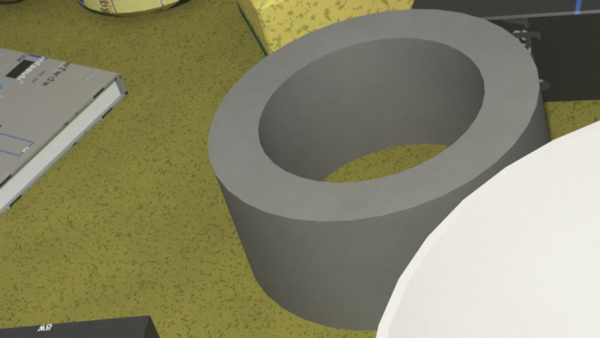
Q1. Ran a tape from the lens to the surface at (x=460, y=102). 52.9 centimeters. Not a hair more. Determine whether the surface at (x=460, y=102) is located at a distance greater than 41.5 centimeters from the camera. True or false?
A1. true

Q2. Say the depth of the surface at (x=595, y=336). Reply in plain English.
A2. 43 centimeters.

